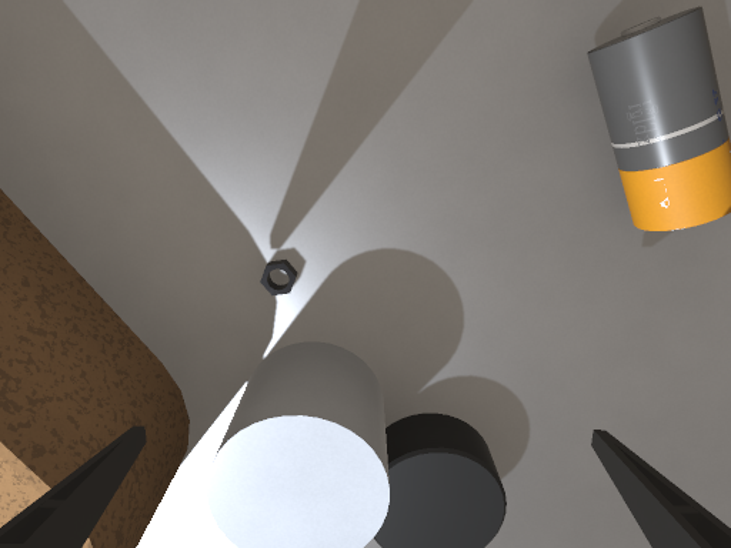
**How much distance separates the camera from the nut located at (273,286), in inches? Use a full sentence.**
The camera sees the nut located at (273,286) at a depth of 6.3 inches.

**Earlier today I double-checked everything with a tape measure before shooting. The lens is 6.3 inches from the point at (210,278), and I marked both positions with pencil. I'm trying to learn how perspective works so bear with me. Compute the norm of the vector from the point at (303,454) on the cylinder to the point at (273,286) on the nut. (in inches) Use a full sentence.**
The direct distance between the point at (303,454) on the cylinder and the point at (273,286) on the nut works out to 2.1 inches.

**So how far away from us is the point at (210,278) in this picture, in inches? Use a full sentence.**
Along the camera's viewing axis, the point at (210,278) is 6.3 inches out.

